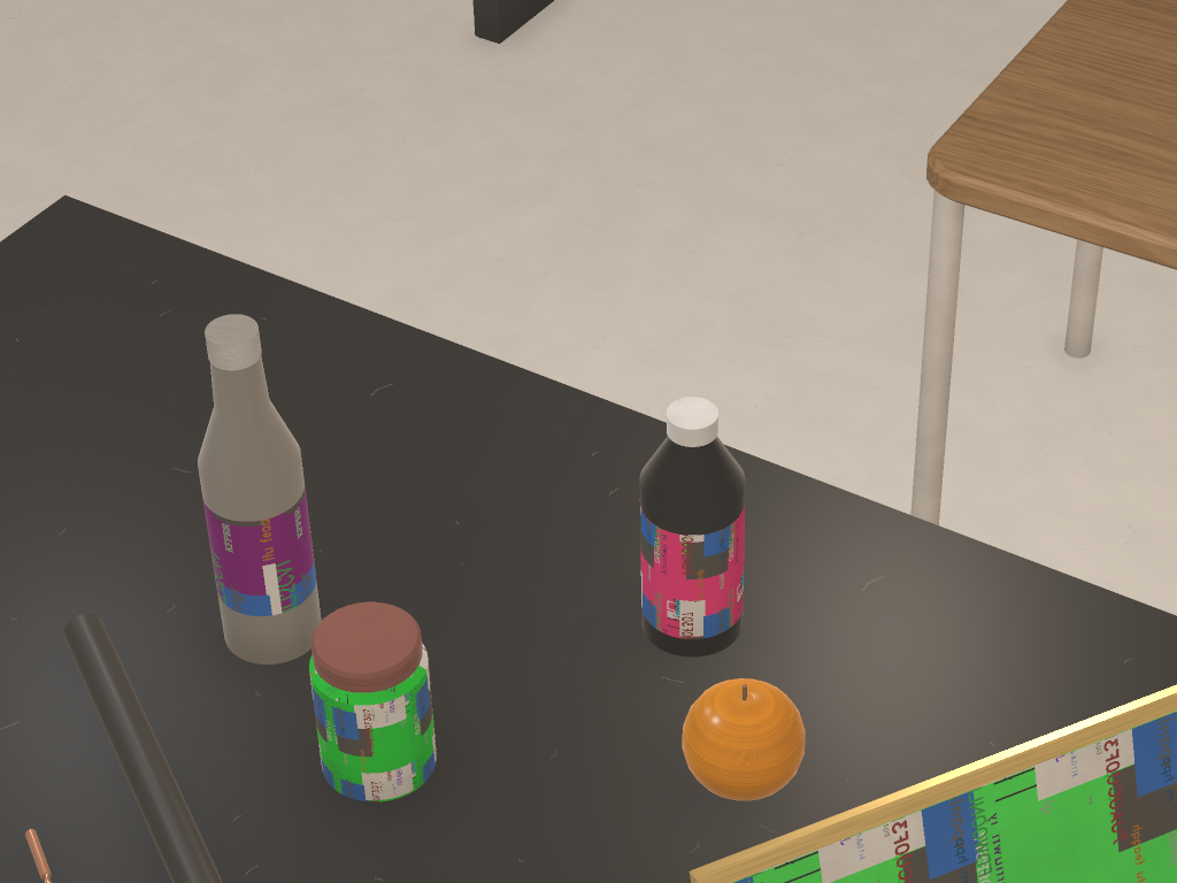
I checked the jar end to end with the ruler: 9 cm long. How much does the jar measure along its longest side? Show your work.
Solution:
True size = 9.0 cm (from the question)
No estimate is needed, so the answer is 9.0 cm.
